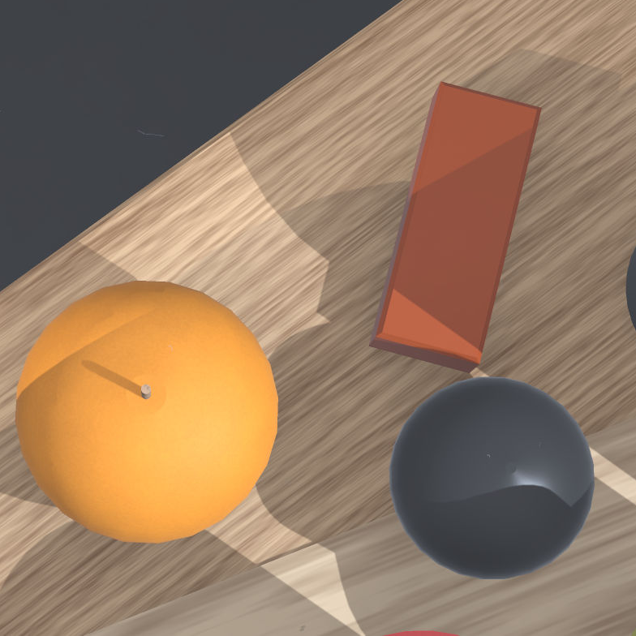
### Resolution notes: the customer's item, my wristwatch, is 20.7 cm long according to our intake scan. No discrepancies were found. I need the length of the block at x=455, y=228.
Around 8.2 cm

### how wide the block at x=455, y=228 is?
Around 3.2 cm

